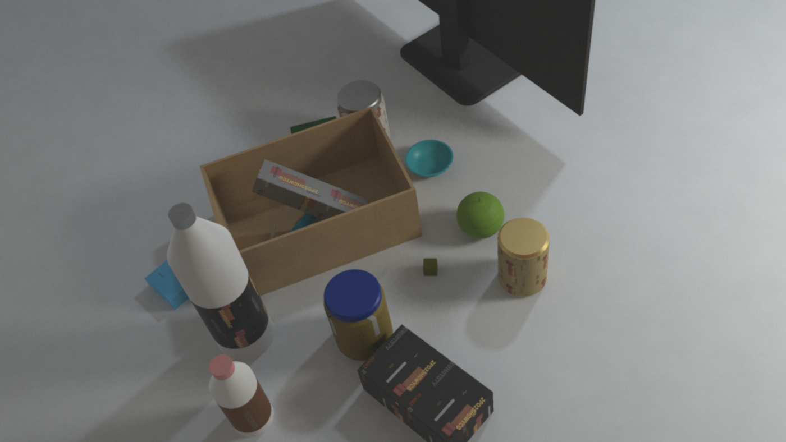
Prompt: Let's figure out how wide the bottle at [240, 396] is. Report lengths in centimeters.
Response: ~5.8 cm

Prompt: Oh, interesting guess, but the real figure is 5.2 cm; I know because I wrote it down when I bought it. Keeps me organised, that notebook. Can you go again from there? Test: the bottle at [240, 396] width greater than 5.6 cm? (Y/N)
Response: N

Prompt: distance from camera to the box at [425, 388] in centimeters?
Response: ~94.8 cm

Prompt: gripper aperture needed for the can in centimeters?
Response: ~6.4 cm

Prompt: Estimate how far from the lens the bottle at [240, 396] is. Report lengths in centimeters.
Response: ~91.7 cm

